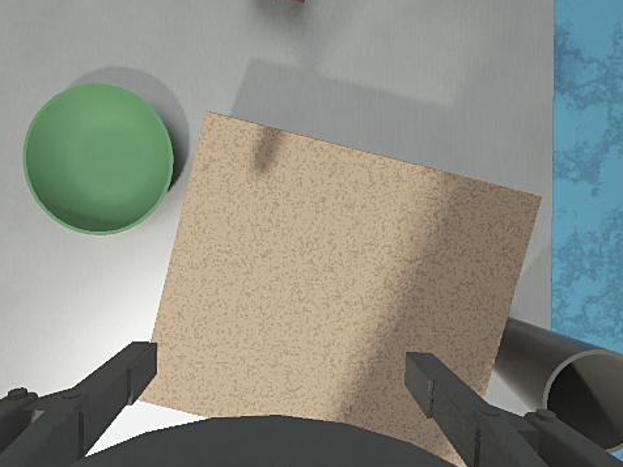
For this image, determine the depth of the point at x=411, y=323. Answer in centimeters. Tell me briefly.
The point at x=411, y=323 sits about 28.5 centimetres away.

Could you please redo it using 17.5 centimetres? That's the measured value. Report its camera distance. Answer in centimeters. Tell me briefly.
I'll go with the given 17.5 centimetres.

